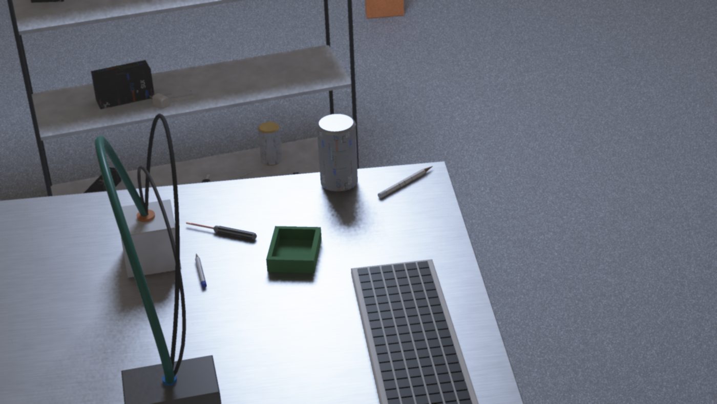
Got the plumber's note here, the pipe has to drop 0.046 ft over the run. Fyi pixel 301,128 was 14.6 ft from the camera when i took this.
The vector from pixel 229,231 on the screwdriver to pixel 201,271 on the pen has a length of 0.4 ft.
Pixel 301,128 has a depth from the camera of 14.6 ft.
